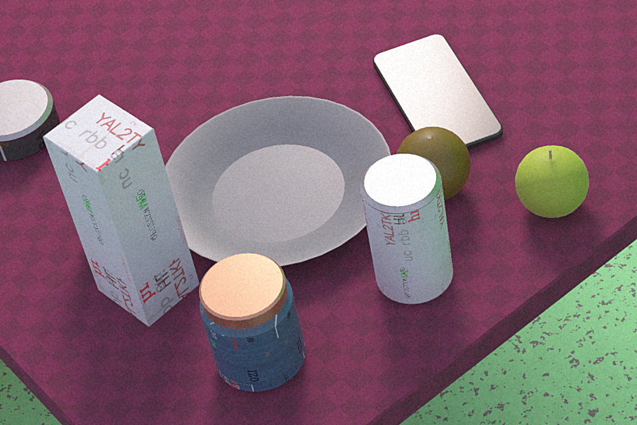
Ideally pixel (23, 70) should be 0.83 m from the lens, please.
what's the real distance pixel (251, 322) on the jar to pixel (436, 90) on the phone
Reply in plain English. It comes to 0.37 m.
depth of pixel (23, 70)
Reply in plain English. Roughly 1.72 m.
